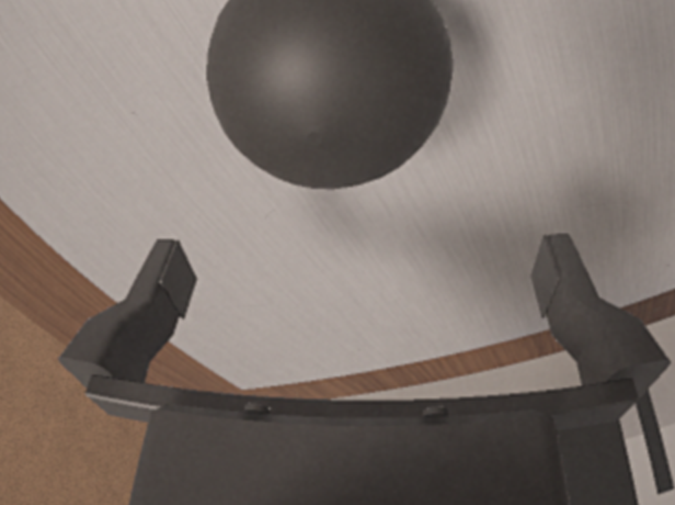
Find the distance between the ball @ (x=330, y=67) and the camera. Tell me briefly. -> Estimated at 85 millimetres.
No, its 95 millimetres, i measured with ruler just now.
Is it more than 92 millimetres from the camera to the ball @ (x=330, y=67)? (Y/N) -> Y.
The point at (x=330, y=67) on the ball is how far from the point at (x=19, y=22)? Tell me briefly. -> It comes to 168 millimetres.
